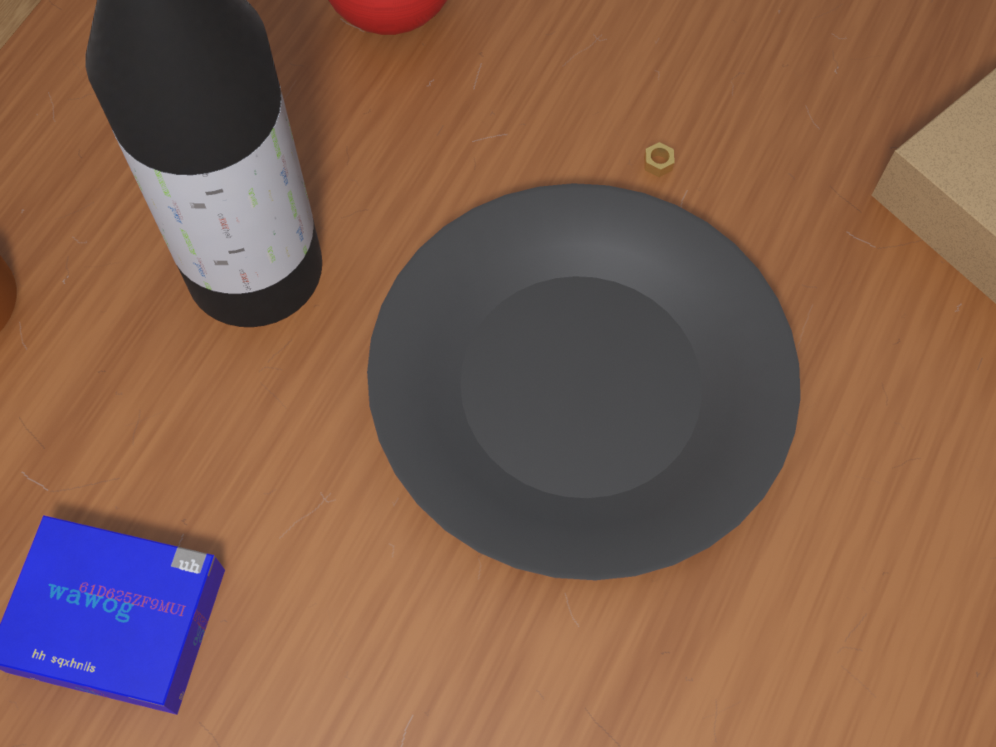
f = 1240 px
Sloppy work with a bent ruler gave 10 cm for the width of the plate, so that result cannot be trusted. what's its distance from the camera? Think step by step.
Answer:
True size ≈ 22.1 cm
Edges: (369, 398), (798, 365)
Size in the image = √((798 − 369)² + (398 − 365)²) = 430 px
Distance = focal length × true size ÷ size in the image = 1240 × 22.1 ÷ 430 = 63.7 cm
